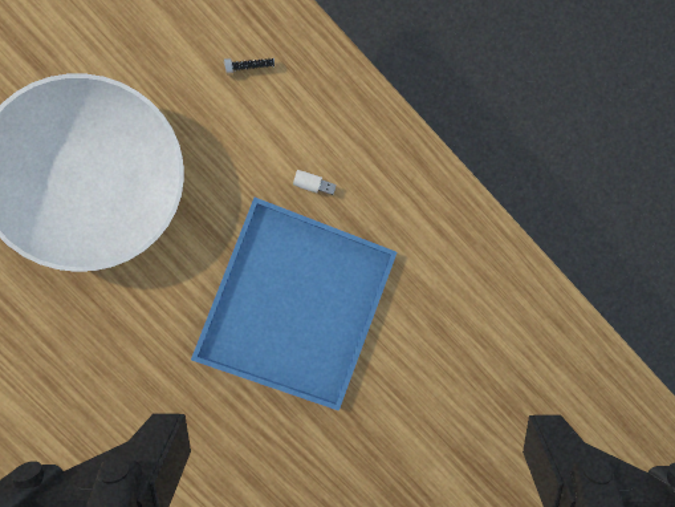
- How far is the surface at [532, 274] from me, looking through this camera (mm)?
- 429 mm
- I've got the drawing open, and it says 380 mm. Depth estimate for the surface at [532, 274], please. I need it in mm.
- 380 mm
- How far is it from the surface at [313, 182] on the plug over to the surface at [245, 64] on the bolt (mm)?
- 91 mm
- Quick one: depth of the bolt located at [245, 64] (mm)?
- 360 mm
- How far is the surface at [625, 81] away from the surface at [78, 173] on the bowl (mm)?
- 1274 mm
